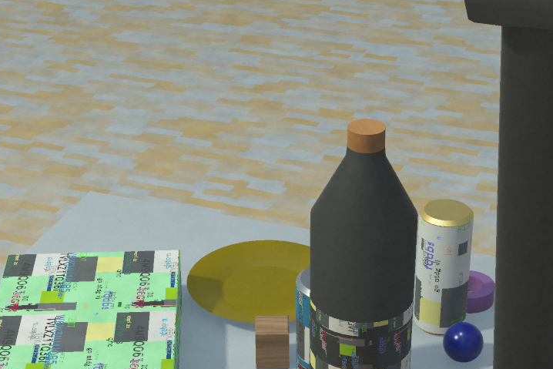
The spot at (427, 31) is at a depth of 418.2 cm.
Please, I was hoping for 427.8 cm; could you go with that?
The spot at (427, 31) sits 418.2 cm from the camera.
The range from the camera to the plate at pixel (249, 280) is 138.3 cm.
